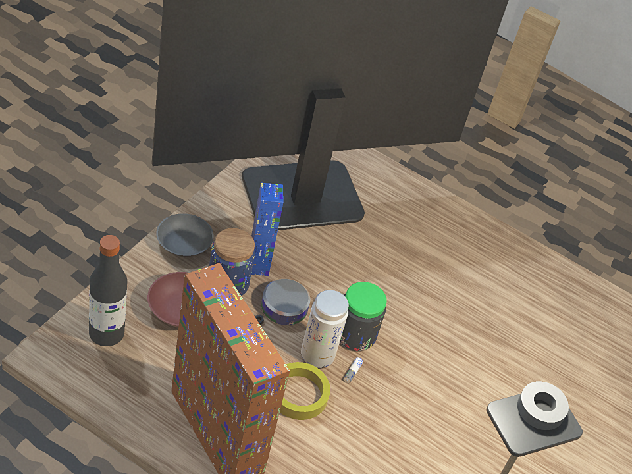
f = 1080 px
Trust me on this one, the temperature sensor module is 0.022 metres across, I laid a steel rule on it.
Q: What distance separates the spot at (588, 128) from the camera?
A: 3.8 metres
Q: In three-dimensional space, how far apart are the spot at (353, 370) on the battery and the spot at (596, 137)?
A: 2.2 metres
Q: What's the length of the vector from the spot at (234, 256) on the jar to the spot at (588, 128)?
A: 2.3 metres
